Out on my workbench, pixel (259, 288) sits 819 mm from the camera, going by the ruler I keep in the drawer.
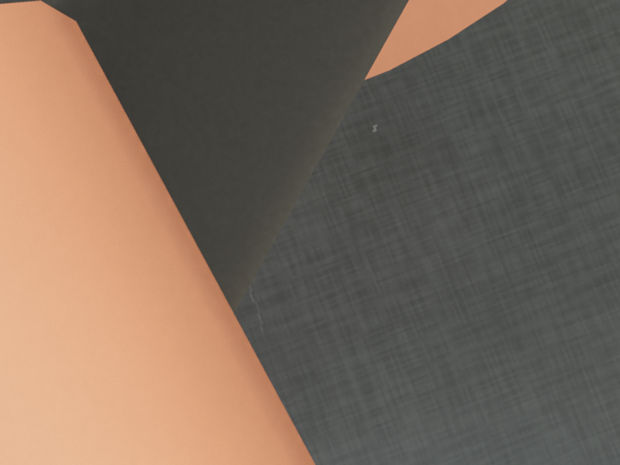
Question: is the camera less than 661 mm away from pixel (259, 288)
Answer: no

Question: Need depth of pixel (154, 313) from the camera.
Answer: 322 mm

